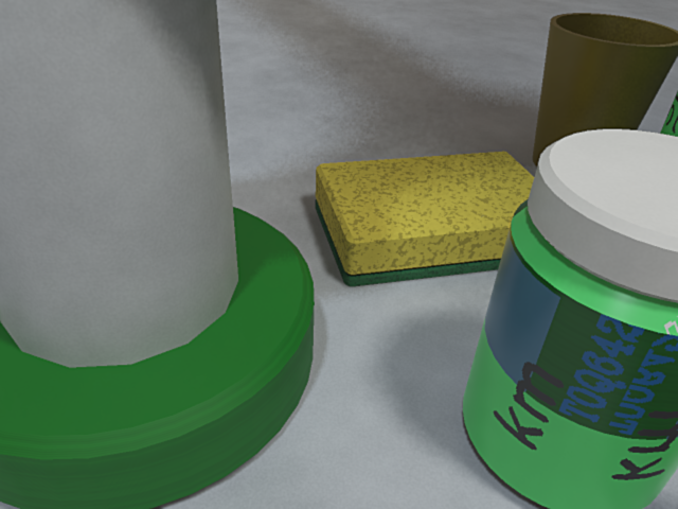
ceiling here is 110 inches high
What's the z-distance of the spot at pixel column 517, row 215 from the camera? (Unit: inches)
It's roughly 5.8 inches from the lens.
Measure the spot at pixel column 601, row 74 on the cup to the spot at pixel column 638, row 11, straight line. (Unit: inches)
~22.5 inches
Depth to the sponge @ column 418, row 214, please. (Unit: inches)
Approximately 9.6 inches.
